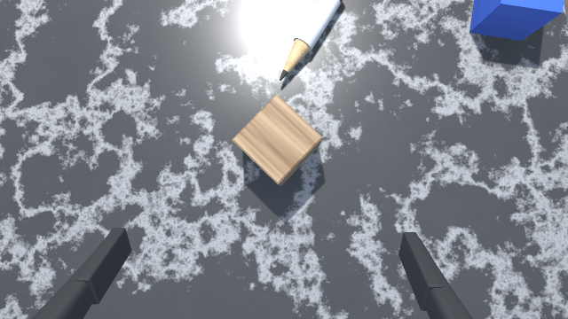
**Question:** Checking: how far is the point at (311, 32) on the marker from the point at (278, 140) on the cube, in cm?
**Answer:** My estimate is 9.8 cm.

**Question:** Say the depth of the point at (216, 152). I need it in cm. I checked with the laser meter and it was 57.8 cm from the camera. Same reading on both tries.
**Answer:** Depth: 57.8 cm.

